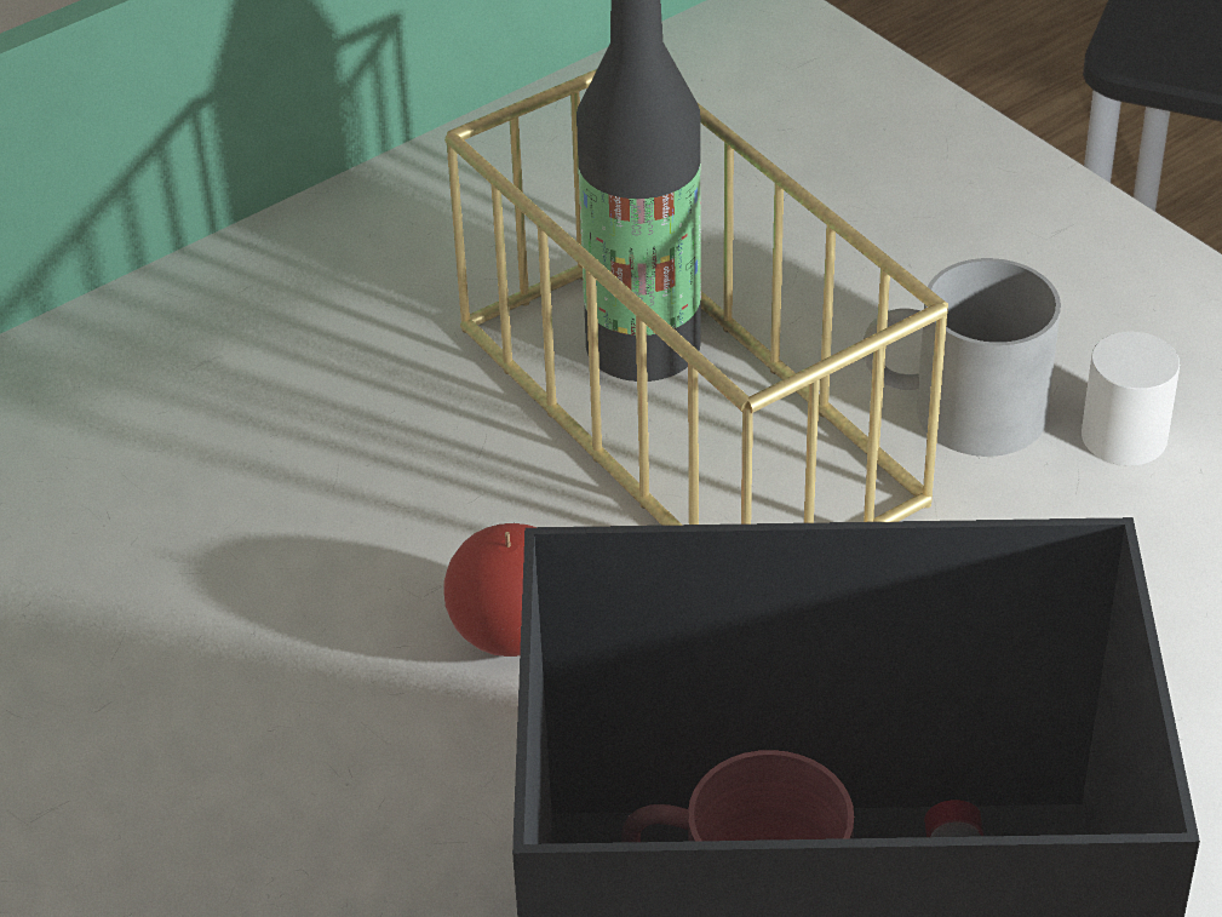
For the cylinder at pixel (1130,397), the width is 0.05 m.
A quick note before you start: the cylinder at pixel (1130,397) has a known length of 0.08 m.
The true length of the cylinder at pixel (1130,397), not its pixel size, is 0.08 m.
